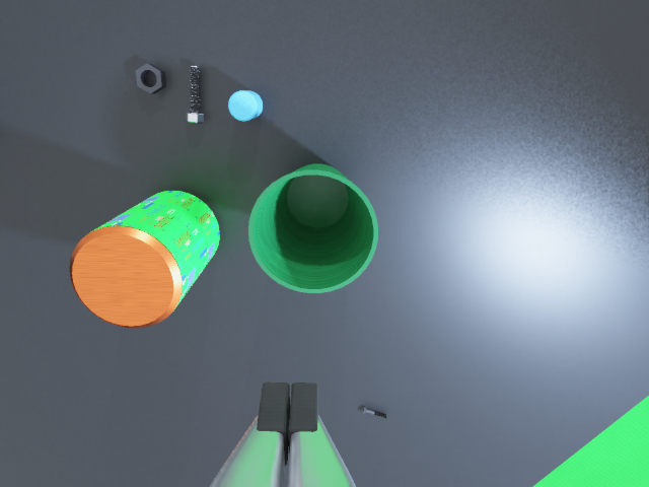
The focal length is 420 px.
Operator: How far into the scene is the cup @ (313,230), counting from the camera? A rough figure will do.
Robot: about 37 cm
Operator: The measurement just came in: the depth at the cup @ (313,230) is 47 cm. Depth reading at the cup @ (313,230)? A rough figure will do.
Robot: 47 cm
